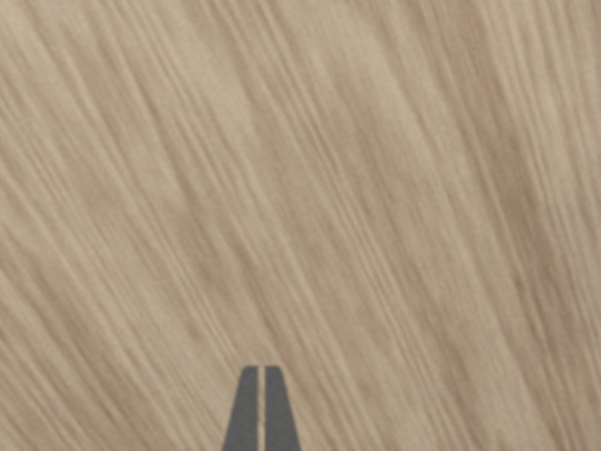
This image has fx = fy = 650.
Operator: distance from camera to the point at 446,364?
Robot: ~146 millimetres
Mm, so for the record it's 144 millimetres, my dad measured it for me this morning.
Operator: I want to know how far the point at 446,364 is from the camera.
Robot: 144 millimetres
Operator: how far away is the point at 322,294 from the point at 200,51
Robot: ~54 millimetres
